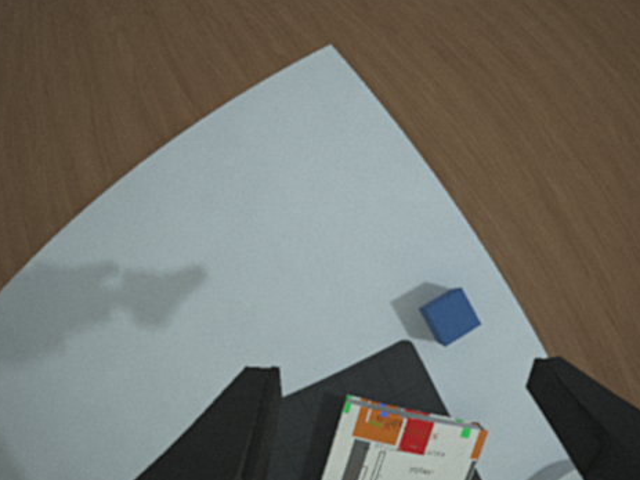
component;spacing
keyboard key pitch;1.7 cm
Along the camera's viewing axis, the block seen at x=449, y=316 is 25 cm out.
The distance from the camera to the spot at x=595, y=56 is 104 cm.
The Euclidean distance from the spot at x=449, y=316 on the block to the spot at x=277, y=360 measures 14 cm.
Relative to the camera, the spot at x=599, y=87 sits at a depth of 102 cm.
